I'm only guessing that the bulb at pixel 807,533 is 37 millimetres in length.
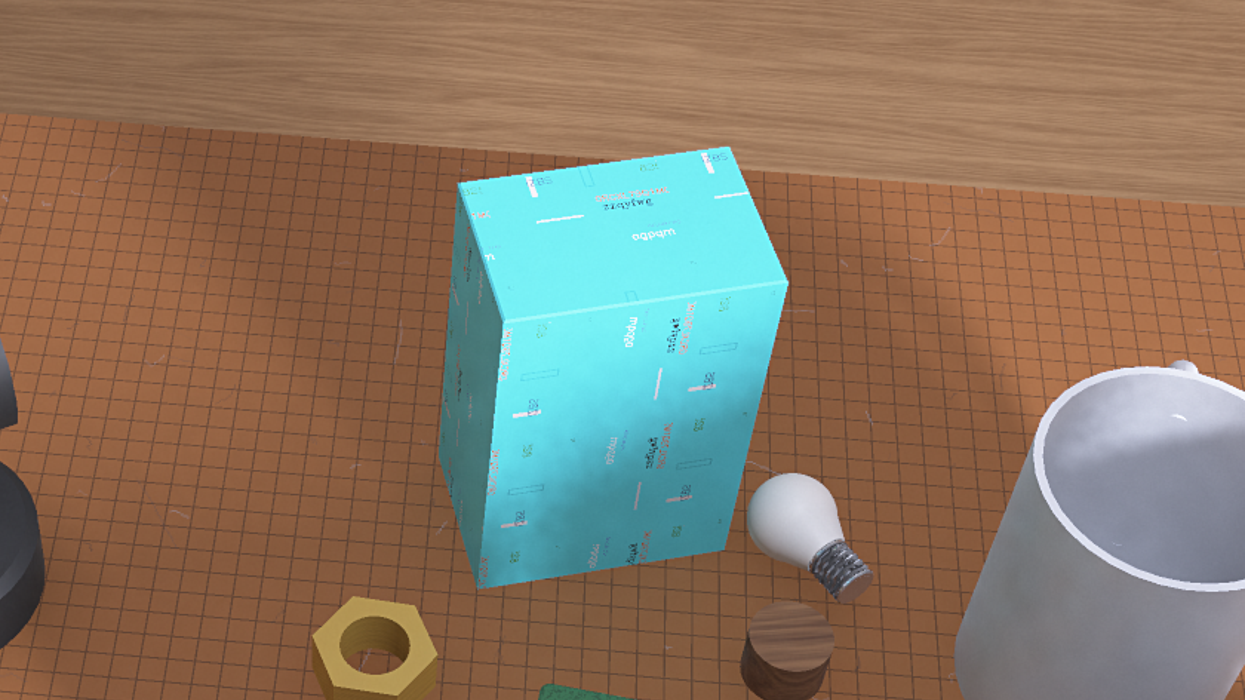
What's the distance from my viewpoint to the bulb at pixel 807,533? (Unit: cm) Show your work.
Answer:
True size ≈ 5.0 cm
Endpoints: (770, 478), (836, 600)
Size in pixels = √((836 − 770)² + (600 − 478)²) = 139 px
Focal length ≈ 2310 px
Depth = focal length × true size ÷ size in pixels = 2310 × 5.0 ÷ 139 = 83.1 cm
